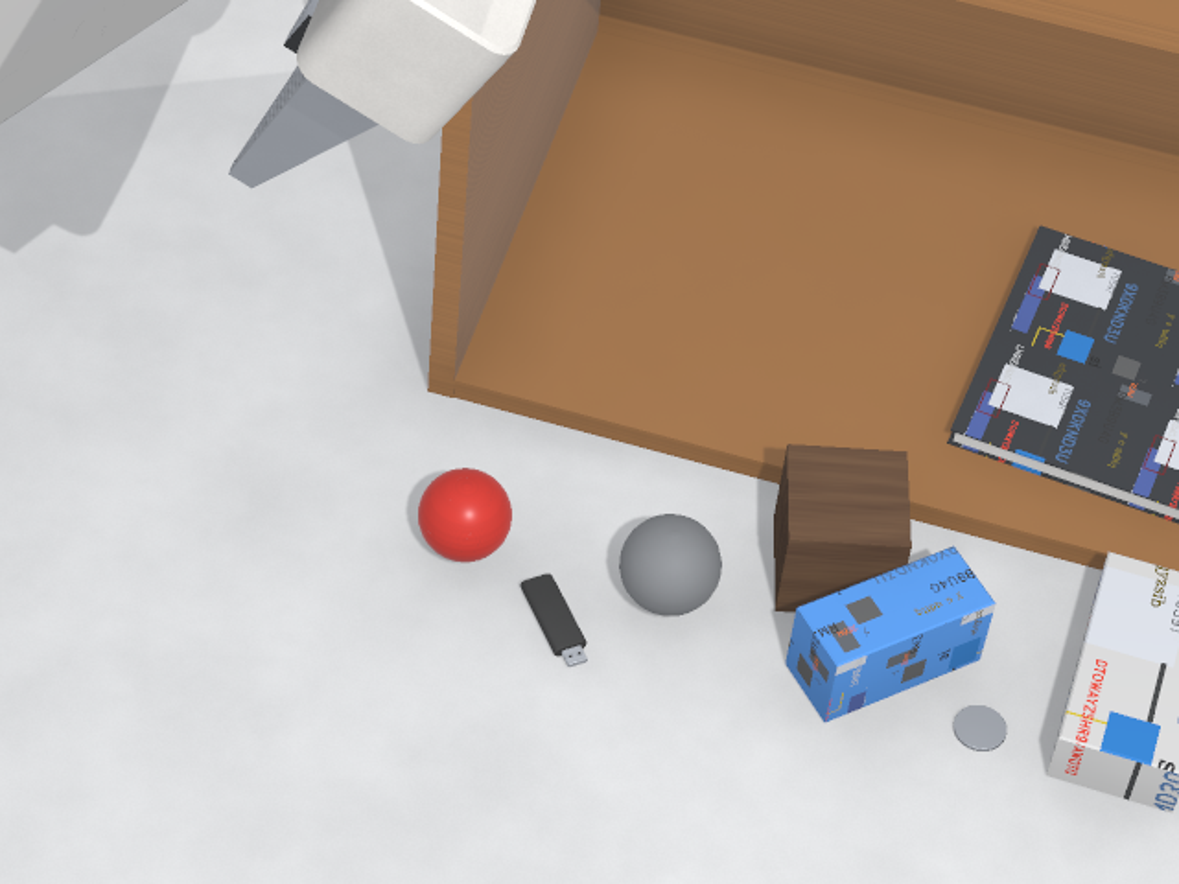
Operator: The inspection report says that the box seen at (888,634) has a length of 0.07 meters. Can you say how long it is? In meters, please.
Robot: 0.07 meters
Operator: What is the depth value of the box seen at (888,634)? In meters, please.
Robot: 1.1 meters
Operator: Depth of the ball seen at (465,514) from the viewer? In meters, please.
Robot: 1.14 meters
